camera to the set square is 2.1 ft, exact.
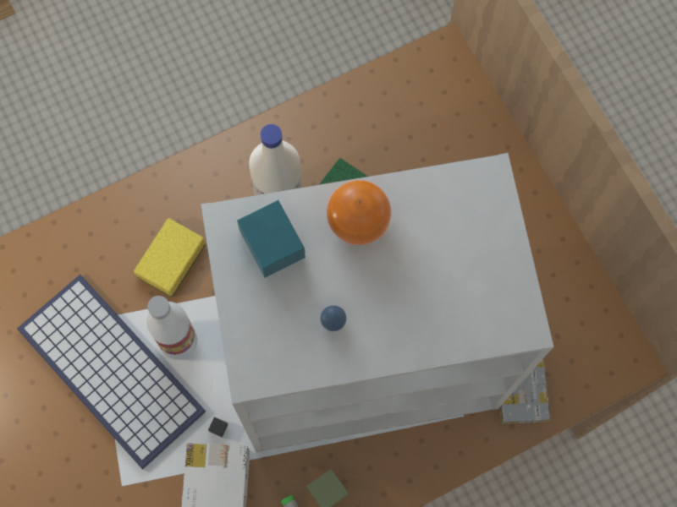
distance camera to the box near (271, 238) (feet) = 4.5
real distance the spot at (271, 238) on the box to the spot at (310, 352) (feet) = 0.5
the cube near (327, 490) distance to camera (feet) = 5.7
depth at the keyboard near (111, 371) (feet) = 6
